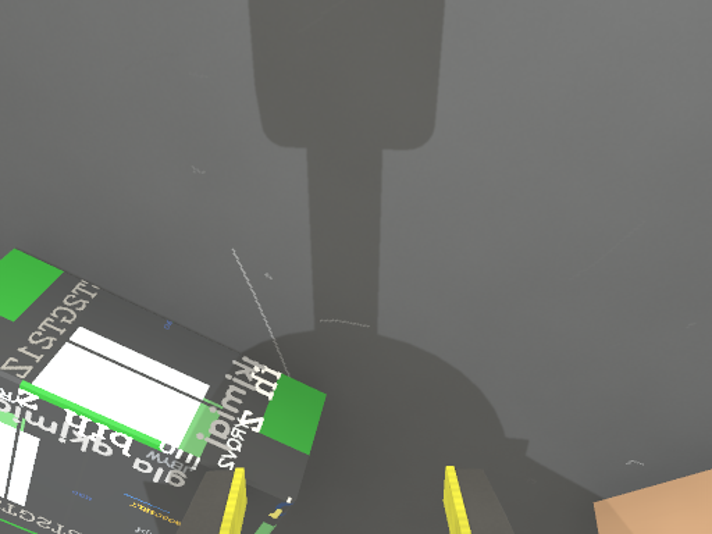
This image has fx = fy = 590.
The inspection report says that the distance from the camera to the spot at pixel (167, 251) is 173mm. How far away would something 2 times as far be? 346mm
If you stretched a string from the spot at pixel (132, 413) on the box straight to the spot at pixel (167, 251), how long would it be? ~46mm
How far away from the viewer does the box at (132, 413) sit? ~160mm
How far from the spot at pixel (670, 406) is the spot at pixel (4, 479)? ~201mm
